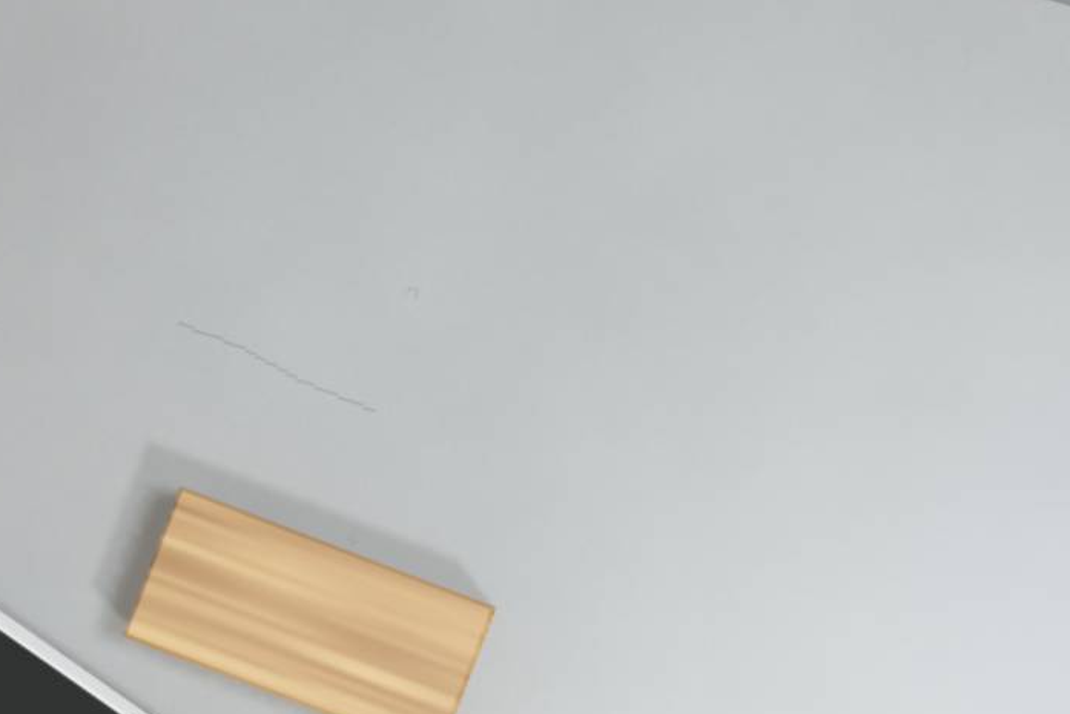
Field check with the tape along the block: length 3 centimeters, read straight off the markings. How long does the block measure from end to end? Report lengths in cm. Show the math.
Actual size ≈ 3.0 cm (given)
There's nothing to calculate: the length is 3.0 cm.
